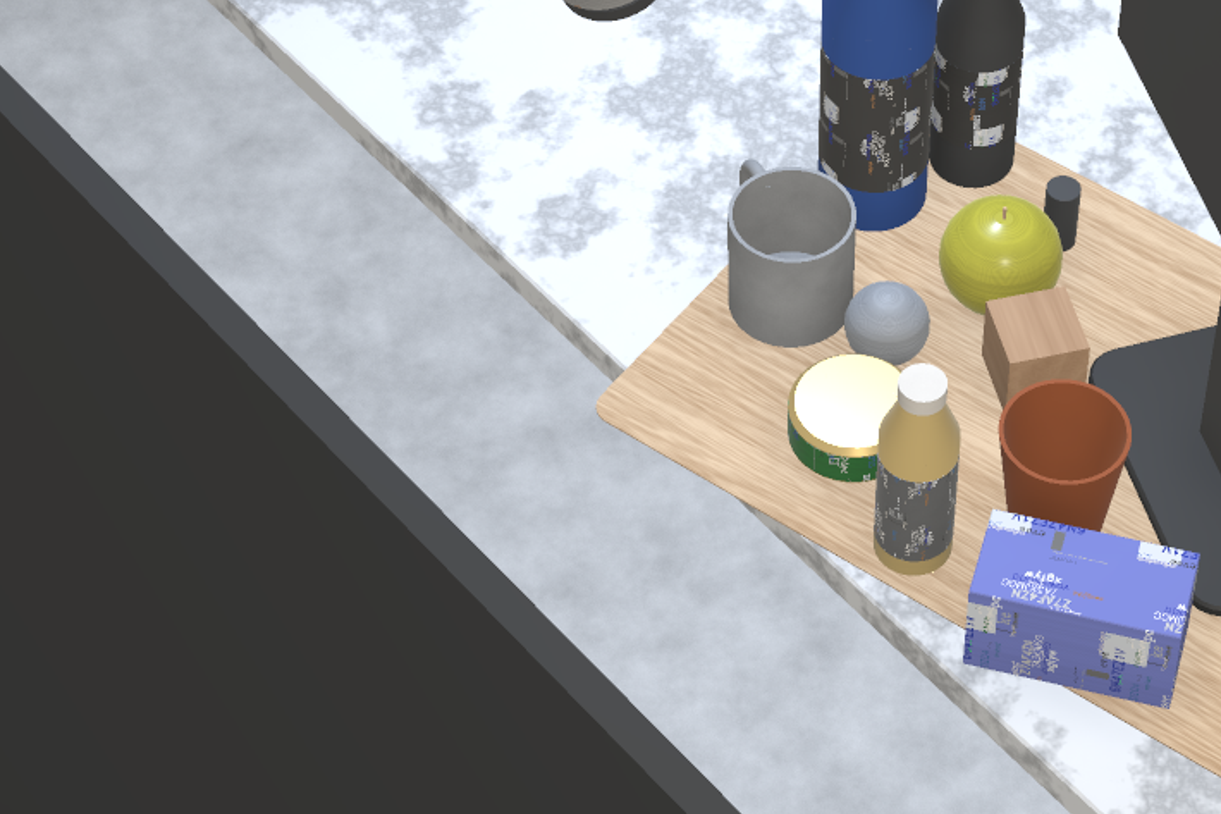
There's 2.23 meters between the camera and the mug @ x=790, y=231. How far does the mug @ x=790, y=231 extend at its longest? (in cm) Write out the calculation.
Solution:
Depth = 223.0 cm (as stated)
Opposite edges: (791, 167), (791, 346)
Apparent span = 346 - 167 = 179 px
Focal length ≈ 3350 px
True span = depth × apparent span / focal length = 223.0 × 179 / 3350 = 11.9 cm
